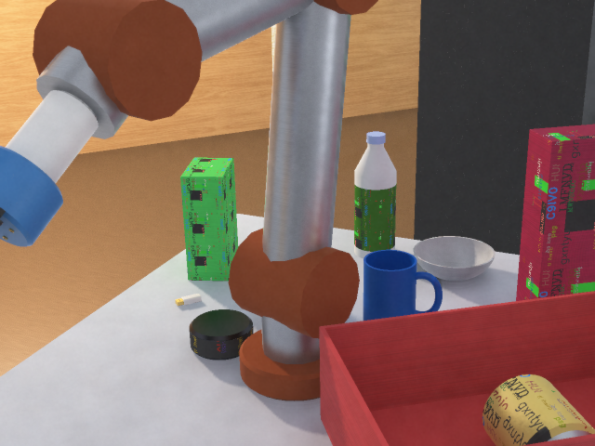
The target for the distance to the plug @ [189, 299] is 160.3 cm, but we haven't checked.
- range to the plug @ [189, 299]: 126.8 cm.
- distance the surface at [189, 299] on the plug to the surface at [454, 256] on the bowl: 43.6 cm.
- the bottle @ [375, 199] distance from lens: 137 cm.
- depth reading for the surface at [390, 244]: 141 cm.
